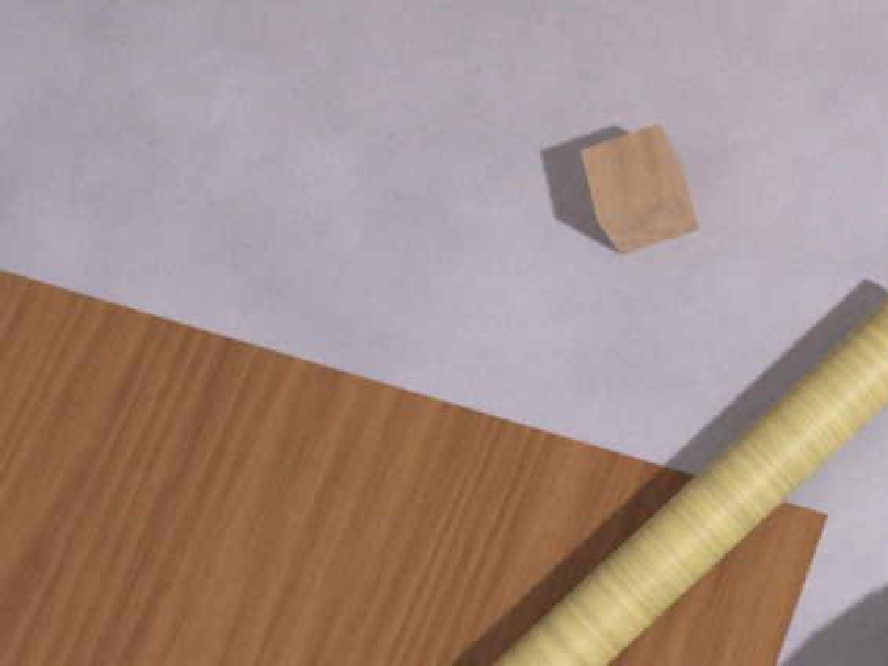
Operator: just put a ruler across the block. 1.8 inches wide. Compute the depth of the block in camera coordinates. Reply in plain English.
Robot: It's 35 inches away.
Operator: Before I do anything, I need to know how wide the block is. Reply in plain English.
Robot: From what you told me, 1.8 inches.
